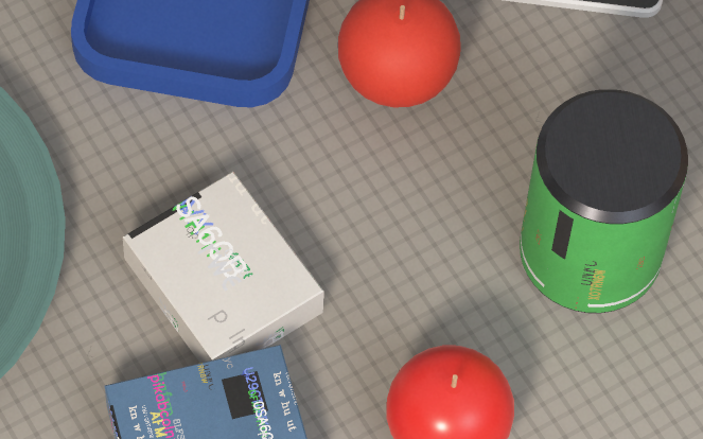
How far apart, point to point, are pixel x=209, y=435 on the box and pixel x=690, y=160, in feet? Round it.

Approximately 1 ft

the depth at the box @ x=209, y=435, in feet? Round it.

Approximately 5 ft

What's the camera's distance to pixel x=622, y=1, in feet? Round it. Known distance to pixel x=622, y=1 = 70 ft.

Roughly 5 ft. The 70 ft figure must have the wrong number or unit.

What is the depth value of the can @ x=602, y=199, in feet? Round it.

Approximately 5 ft

